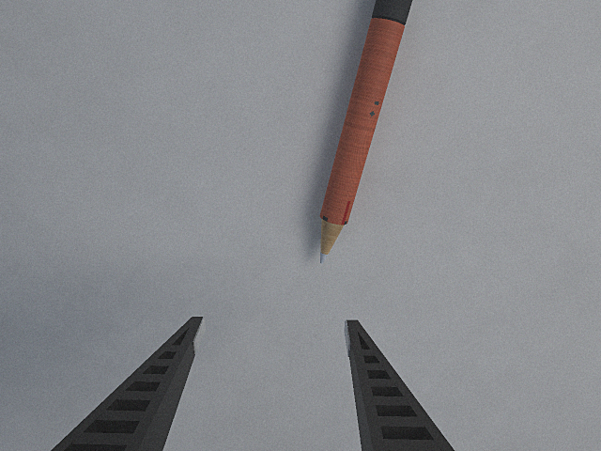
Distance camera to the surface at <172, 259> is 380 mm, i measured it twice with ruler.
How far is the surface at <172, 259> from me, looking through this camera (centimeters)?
38

